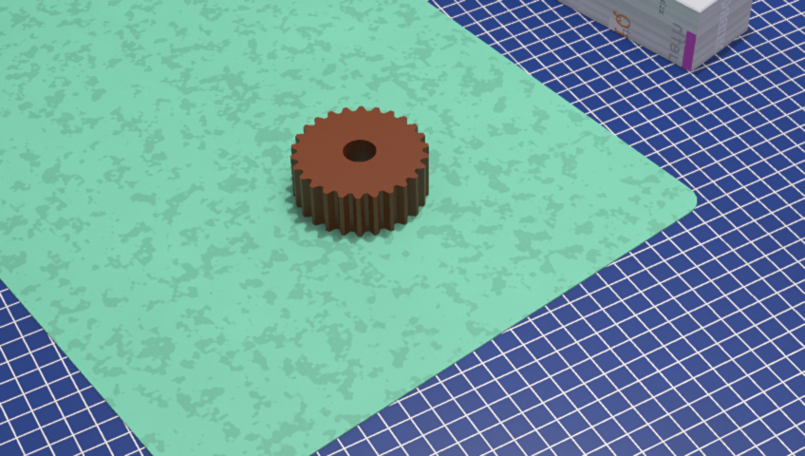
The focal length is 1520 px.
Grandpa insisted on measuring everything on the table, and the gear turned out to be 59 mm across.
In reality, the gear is 59 mm wide.
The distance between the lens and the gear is 652 mm.
